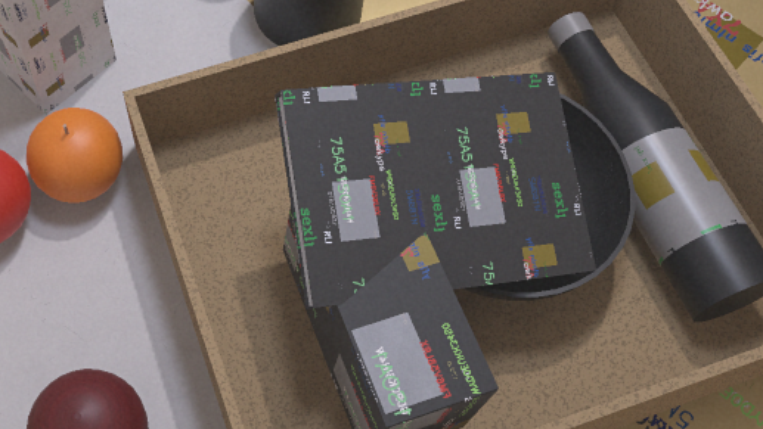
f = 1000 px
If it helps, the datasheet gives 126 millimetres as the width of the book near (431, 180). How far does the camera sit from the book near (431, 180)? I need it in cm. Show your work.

Actual span ≈ 12.6 cm (given)
Edges: (422, 82), (448, 282)
Span in pixels = sqrt((448 - 422)^2 + (282 - 82)^2) = 202 px
Depth = focal length * actual span / span in pixels = 1000 * 12.6 / 202 = 62.4 cm
